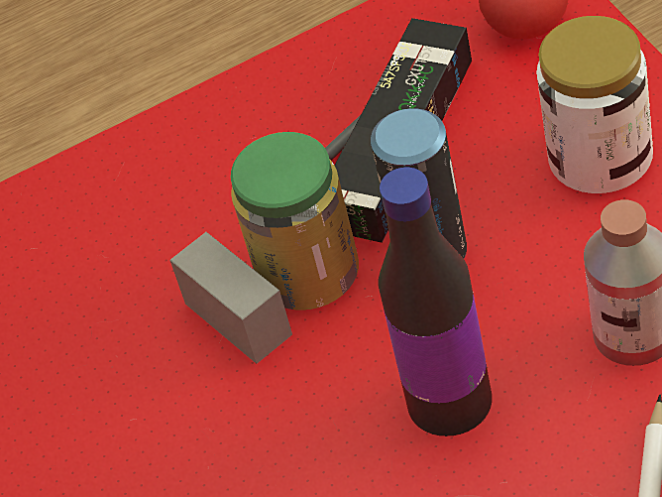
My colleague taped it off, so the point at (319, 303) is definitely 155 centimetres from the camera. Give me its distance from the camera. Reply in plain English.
The point at (319, 303) is at a depth of 155 centimetres.
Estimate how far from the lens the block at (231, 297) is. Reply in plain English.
The depth at the block at (231, 297) is 151 centimetres.
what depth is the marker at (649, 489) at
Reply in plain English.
The marker at (649, 489) is at a depth of 140 centimetres.
